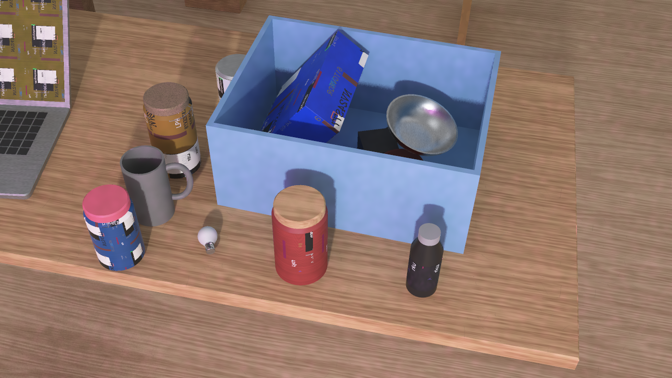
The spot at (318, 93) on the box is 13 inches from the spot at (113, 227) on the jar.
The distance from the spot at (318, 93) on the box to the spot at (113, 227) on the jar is 13 inches.
